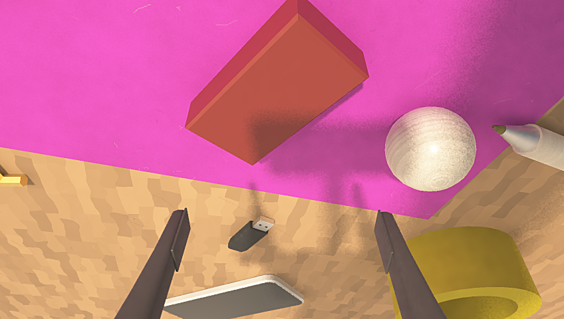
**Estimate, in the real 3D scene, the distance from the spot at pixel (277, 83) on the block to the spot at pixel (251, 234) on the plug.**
15.5 centimeters

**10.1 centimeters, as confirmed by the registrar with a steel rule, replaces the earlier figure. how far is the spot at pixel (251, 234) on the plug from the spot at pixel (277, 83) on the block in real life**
10.1 centimeters

